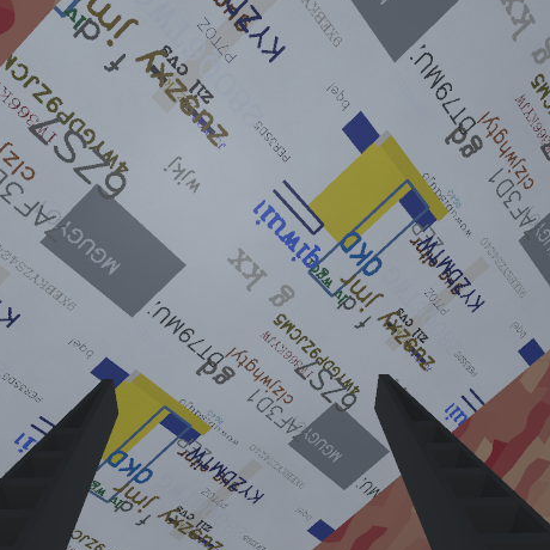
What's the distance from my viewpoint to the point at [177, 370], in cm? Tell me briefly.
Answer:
Depth: 14.2 cm.
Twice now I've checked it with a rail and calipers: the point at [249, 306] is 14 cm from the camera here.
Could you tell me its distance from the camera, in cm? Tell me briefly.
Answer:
Depth: 14 cm.
